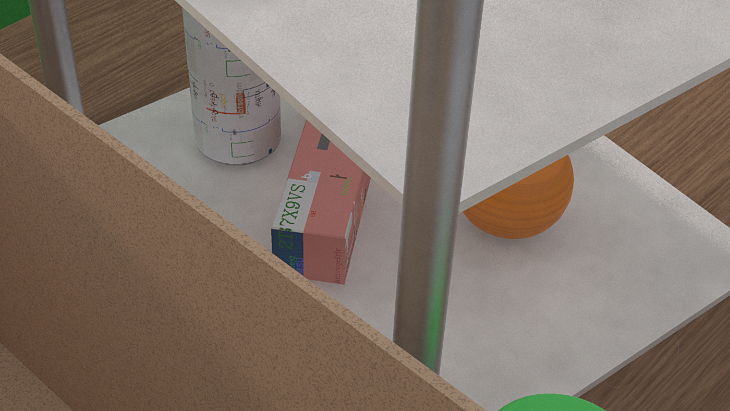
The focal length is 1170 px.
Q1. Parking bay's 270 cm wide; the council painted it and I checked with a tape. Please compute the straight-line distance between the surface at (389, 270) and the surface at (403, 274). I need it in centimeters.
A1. 22.9 cm.

